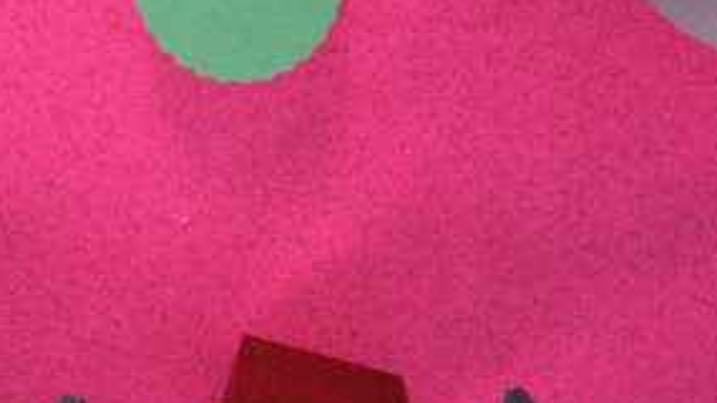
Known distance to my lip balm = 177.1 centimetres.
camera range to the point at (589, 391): 19.5 centimetres
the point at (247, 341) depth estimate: 17.7 centimetres
